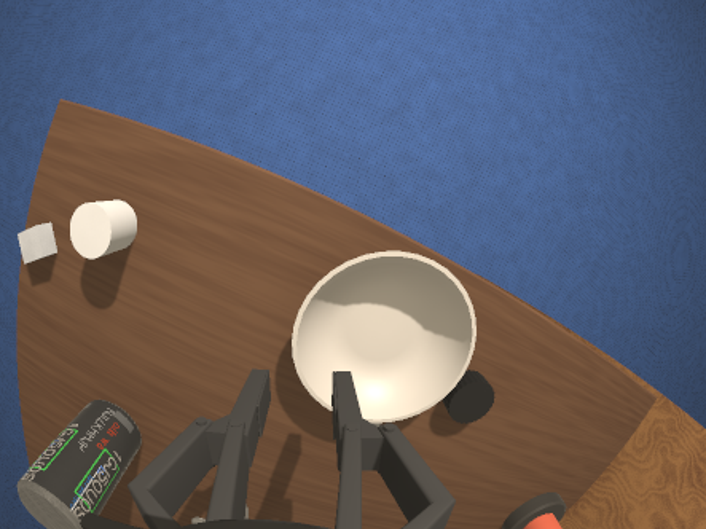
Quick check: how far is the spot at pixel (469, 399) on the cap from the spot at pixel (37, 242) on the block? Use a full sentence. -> Measured in 3D, the distance from the spot at pixel (469, 399) on the cap to the spot at pixel (37, 242) on the block is 362 millimeters.
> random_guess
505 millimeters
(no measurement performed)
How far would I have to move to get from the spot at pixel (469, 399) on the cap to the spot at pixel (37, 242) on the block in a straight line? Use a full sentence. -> A straight line from the spot at pixel (469, 399) on the cap to the spot at pixel (37, 242) on the block would be 362 millimeters long.
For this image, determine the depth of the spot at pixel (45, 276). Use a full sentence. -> The distance between the lens and the spot at pixel (45, 276) is 205 millimeters.
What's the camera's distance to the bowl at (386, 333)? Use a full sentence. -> In camera coordinates, the bowl at (386, 333) has a depth of 236 millimeters.
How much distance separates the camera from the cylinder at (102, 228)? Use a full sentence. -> The distance from the camera to the cylinder at (102, 228) is 173 millimeters.
